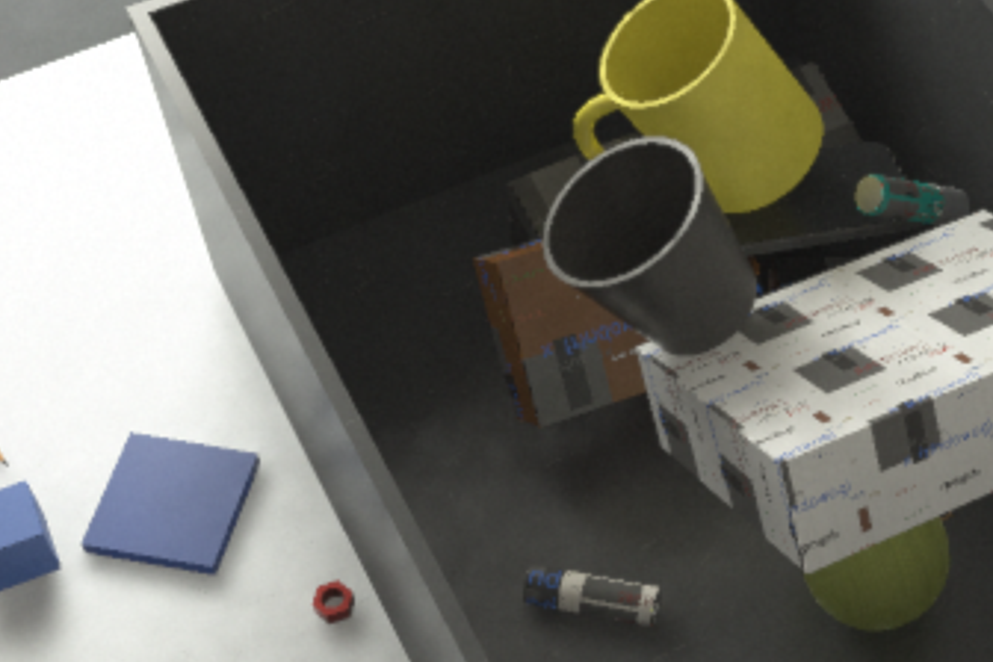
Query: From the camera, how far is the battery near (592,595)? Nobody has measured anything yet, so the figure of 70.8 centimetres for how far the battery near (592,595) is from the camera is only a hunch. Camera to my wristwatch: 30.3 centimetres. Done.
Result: Estimated at 112.5 centimetres.
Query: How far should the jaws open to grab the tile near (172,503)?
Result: Just about 7.6 centimetres.
